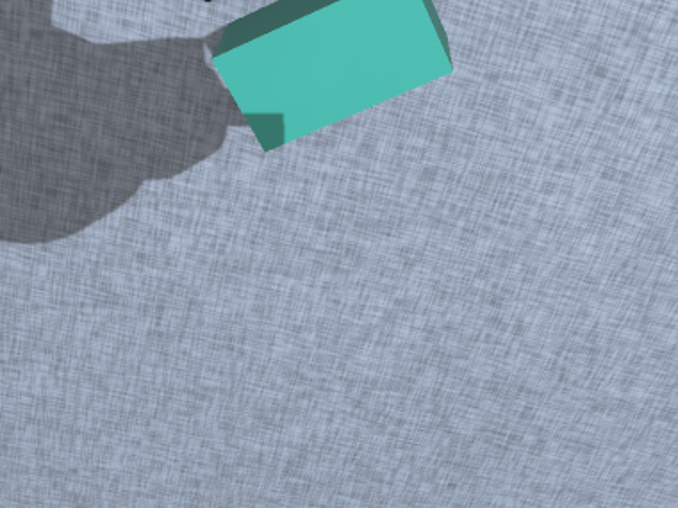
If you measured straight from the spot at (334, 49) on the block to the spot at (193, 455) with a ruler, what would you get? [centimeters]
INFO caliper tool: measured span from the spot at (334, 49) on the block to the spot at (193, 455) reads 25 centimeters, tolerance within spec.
25
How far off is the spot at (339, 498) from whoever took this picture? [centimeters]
51.3
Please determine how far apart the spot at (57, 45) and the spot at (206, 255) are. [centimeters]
11
